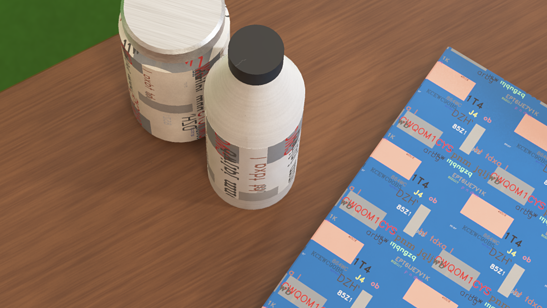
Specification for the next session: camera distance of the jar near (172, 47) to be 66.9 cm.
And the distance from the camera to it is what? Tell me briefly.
Depth: 69.9 cm.
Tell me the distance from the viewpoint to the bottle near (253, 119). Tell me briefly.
It's roughly 68.3 cm from the lens.
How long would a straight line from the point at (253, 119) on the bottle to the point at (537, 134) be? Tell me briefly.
21.4 cm
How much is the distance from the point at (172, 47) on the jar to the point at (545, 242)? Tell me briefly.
Estimated: 26.2 cm.
